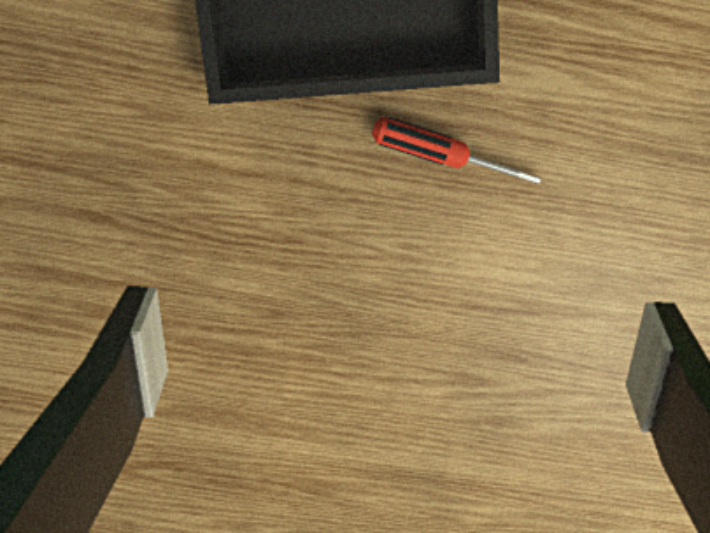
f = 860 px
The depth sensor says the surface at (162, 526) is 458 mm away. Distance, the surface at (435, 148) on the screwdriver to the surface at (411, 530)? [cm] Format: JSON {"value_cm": 20.6}
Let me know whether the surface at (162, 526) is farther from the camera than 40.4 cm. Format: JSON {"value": true}
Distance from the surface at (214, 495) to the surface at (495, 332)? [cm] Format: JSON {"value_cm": 16.8}
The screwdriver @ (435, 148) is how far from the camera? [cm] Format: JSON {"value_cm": 37.9}
